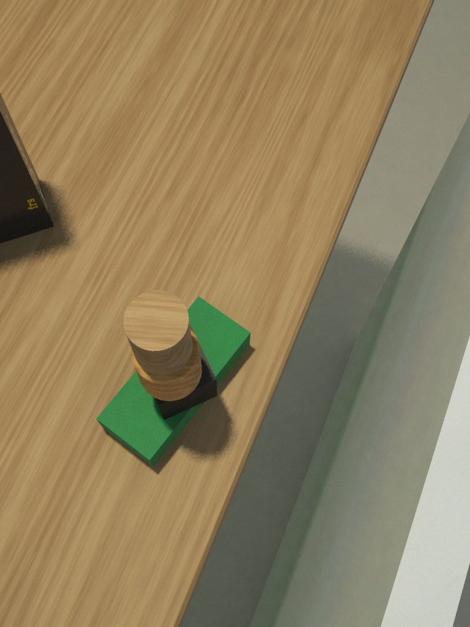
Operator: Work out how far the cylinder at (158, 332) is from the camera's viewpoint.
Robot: 11.1 inches.
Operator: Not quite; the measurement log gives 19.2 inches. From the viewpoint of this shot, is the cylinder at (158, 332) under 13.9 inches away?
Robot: No.
